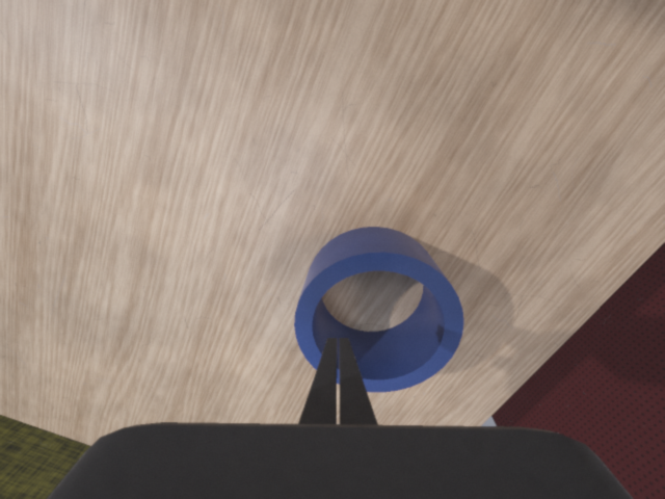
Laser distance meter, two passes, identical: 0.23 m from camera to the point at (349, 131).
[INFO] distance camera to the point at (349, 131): 0.23 m
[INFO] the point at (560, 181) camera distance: 0.234 m
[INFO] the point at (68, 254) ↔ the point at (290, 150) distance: 0.268 m
